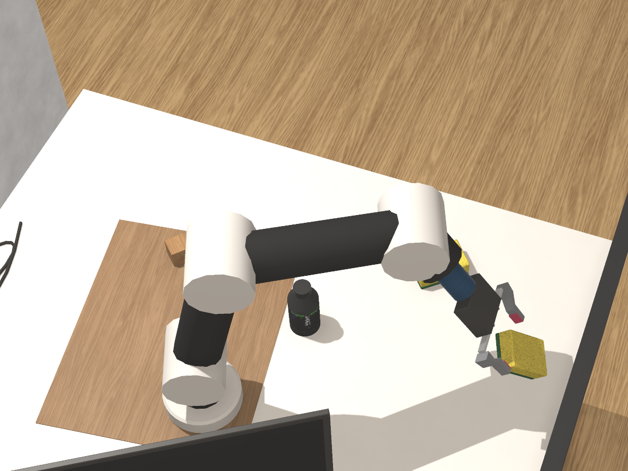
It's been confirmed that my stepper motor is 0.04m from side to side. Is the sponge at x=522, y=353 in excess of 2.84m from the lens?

Nope.

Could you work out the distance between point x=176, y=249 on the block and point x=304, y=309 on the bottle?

Measured point to point, point x=176, y=249 on the block and point x=304, y=309 on the bottle are 0.28m apart.

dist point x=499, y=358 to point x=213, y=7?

Between point x=499, y=358 and point x=213, y=7, the distance is 2.25m.

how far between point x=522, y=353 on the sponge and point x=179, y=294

The direct distance between point x=522, y=353 on the sponge and point x=179, y=294 works out to 0.61m.

